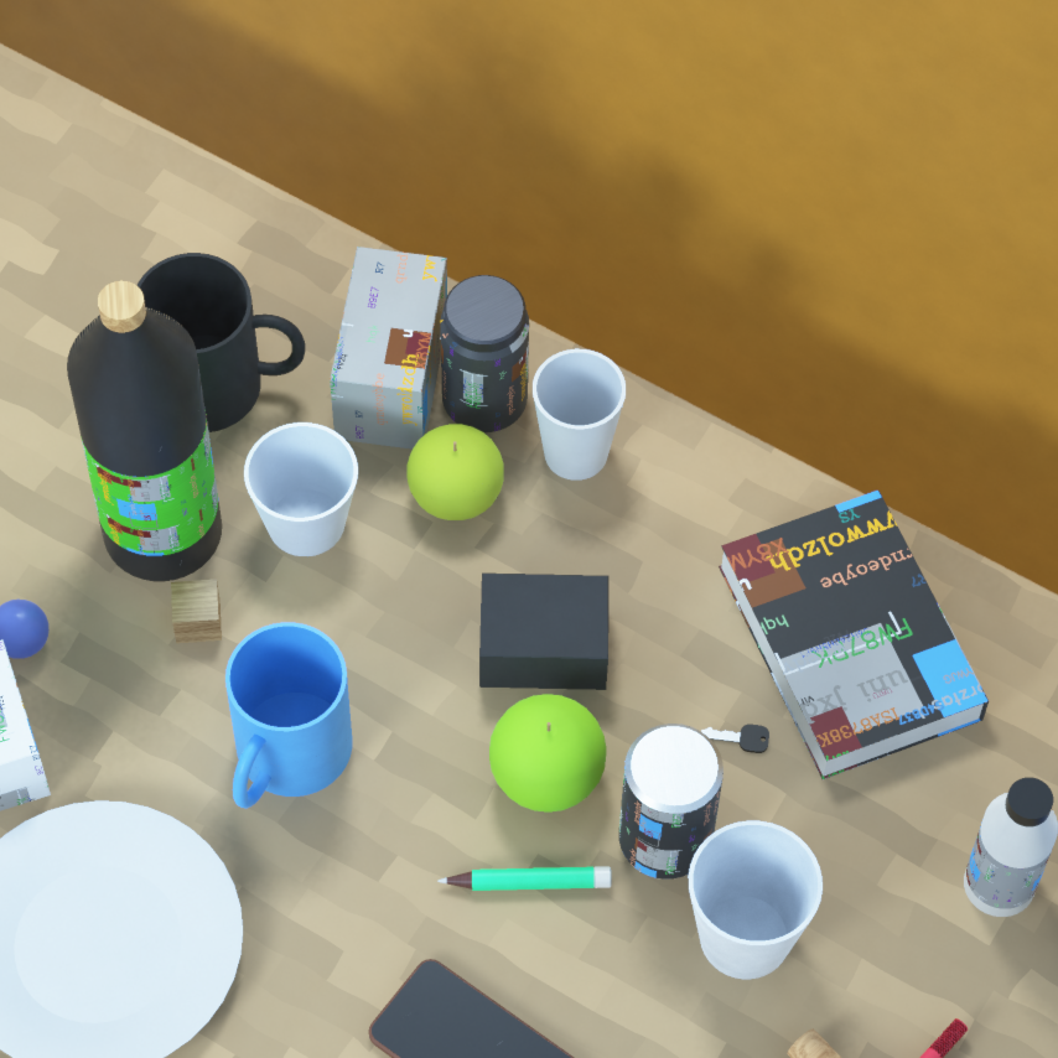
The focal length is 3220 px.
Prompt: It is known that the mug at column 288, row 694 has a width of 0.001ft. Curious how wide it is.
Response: About 0.3ft, going by the photo. Is 0.001ft a typo?

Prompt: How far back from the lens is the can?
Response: 7ft

